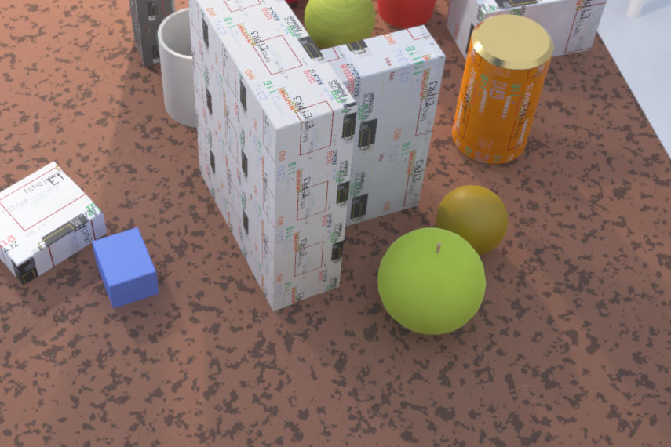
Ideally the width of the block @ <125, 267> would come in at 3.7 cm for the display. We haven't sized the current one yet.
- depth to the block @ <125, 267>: 78.8 cm
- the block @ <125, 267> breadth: 3.9 cm
